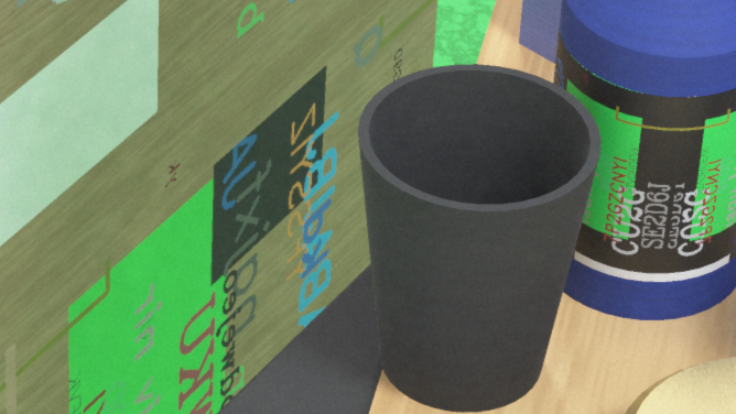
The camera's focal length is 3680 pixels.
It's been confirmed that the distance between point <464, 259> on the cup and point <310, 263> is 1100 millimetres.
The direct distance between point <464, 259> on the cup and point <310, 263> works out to 1100 millimetres.
